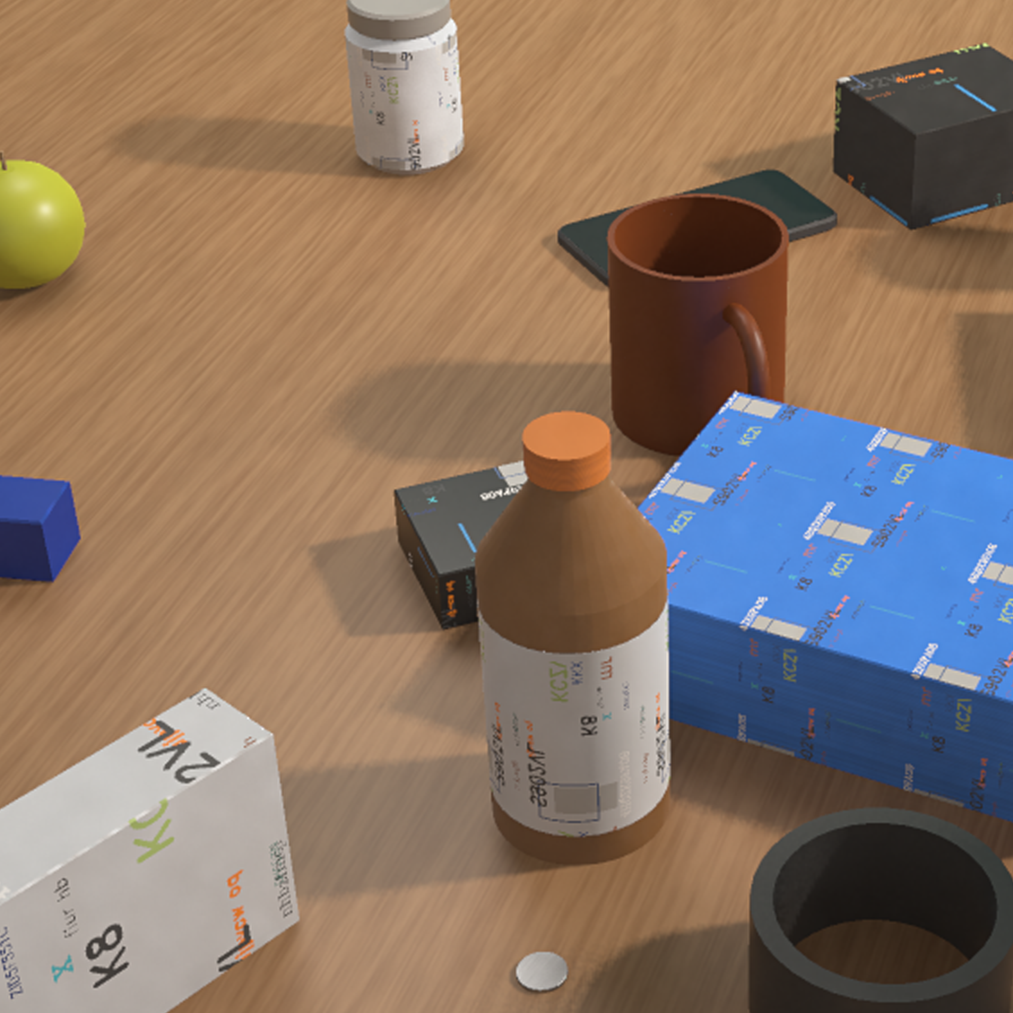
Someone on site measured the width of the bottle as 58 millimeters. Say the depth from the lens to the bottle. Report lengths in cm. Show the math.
Real size ≈ 5.8 cm (your figure)
Opposite edges: (481, 641), (667, 636)
Size in pixels = √((667 − 481)² + (641 − 636)²) = 186 px
Focal length ≈ 2280 px
Depth = focal length × real size / size in pixels = 2280 × 5.8 / 186 = 71.1 cm
